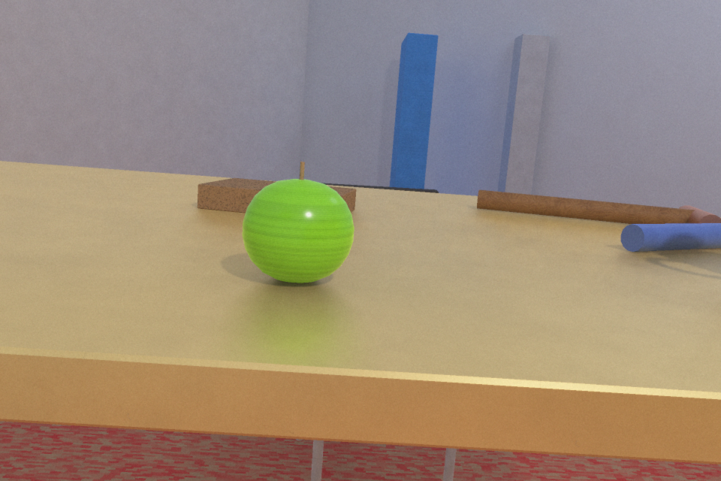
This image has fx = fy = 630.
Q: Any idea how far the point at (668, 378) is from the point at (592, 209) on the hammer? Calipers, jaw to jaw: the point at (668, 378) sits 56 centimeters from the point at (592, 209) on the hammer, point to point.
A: I'll go with the given 56 centimeters.
